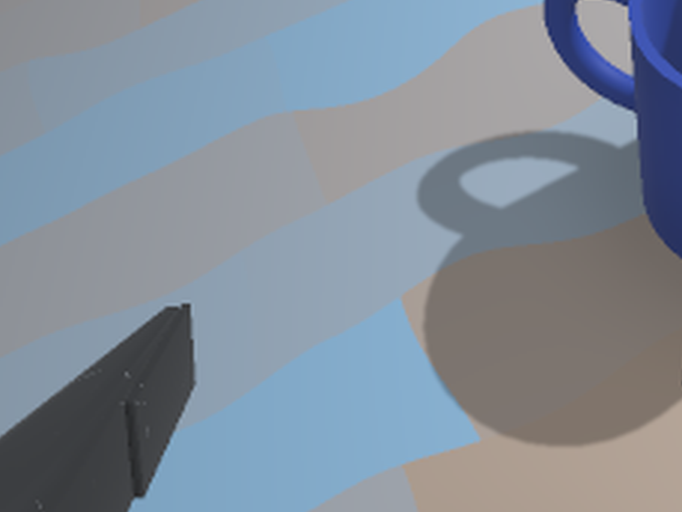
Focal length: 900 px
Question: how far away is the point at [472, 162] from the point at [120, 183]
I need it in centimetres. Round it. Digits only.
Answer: 14

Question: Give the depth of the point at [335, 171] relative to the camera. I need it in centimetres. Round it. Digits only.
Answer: 32

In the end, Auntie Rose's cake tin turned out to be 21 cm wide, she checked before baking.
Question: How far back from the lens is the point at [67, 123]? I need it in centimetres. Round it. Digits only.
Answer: 38

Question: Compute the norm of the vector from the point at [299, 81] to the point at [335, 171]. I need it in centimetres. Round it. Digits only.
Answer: 5

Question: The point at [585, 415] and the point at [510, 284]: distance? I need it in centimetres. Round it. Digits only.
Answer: 5

